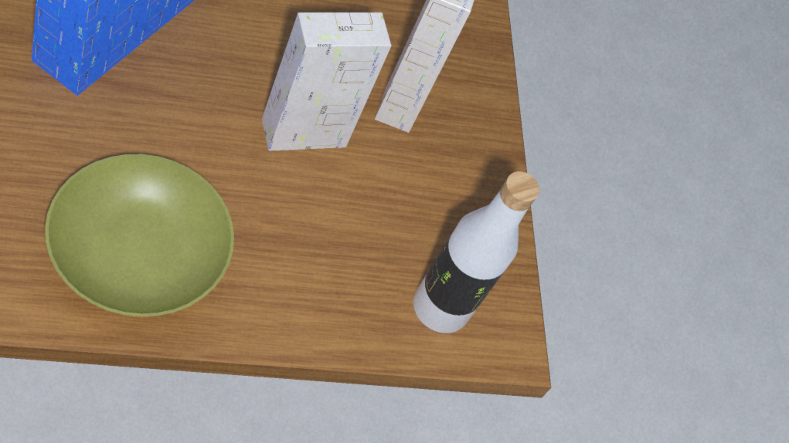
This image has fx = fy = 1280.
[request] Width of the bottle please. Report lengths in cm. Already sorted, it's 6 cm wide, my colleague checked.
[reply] 6 cm
